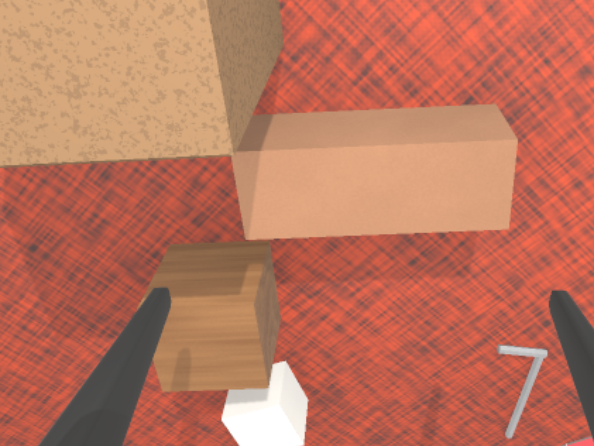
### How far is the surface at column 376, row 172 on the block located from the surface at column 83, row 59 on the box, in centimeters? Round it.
approx. 9 centimeters

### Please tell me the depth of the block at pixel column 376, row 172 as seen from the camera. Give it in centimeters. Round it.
approx. 17 centimeters

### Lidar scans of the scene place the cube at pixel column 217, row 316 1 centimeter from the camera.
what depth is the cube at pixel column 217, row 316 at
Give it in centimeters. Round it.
That 1 centimeter doesn't fit this picture. I'd estimate 19 centimeters.

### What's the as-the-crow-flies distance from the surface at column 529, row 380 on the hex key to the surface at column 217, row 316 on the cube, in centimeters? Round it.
approx. 14 centimeters

